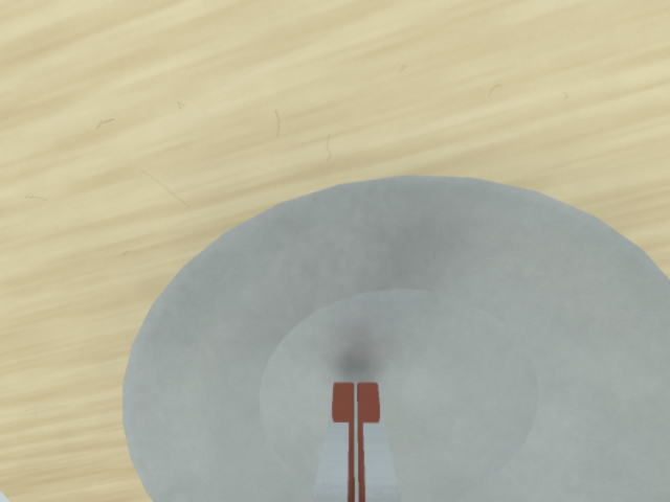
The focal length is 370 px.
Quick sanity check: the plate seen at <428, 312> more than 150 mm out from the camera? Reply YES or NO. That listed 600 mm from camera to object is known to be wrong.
NO.

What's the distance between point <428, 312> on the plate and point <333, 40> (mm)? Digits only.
74

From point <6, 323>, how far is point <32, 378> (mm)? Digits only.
21

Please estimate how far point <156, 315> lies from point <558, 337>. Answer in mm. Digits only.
106

